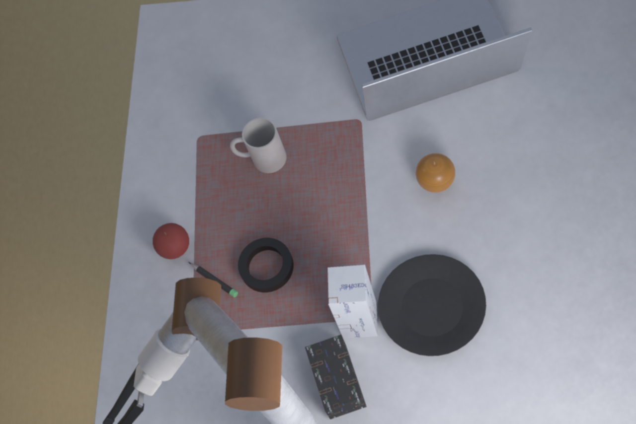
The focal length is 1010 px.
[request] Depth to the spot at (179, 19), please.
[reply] approximately 2.42 metres
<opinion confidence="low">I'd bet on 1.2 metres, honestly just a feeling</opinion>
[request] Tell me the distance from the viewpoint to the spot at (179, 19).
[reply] approximately 2.42 metres
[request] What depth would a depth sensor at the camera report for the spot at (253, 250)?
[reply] approximately 2.1 metres
